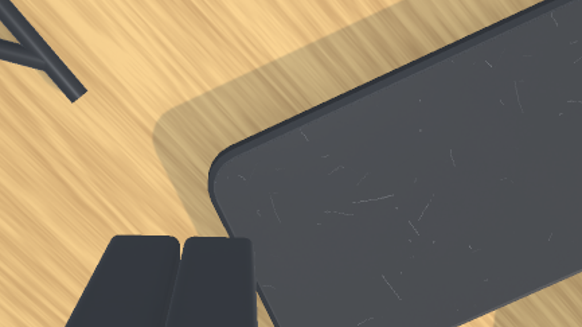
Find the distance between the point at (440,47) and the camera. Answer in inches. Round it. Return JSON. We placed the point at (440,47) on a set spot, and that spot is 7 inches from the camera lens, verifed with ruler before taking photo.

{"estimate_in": 7}

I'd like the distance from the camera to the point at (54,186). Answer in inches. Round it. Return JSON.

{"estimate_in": 7}

